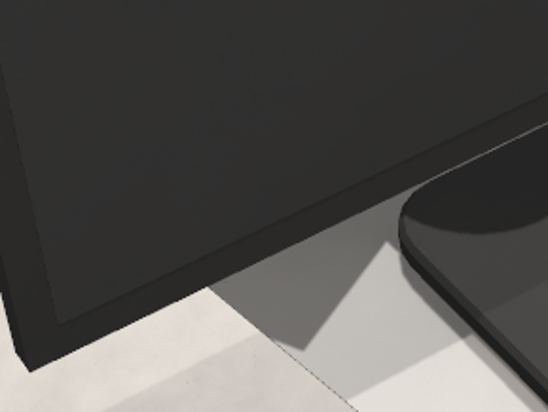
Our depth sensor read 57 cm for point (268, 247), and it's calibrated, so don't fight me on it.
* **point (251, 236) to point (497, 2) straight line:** 10.7 cm
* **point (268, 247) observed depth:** 57 cm
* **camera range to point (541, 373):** 69.3 cm
